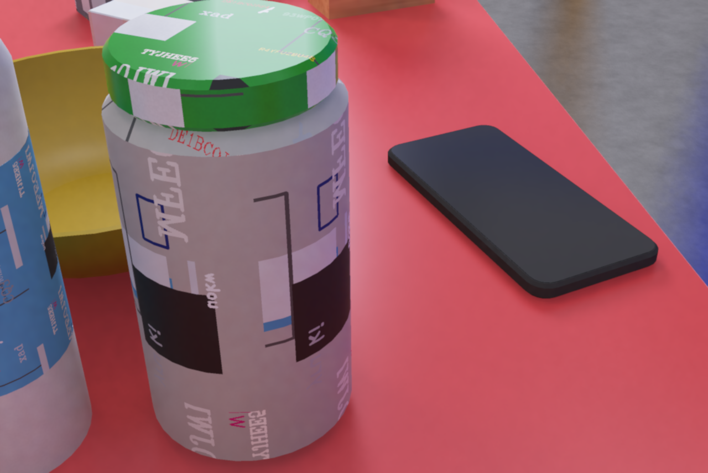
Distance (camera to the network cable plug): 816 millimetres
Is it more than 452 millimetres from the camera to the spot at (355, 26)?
yes
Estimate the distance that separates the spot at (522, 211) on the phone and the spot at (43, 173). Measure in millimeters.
248
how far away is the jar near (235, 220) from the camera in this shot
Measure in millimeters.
253
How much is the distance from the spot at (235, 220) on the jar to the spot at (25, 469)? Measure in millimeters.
124
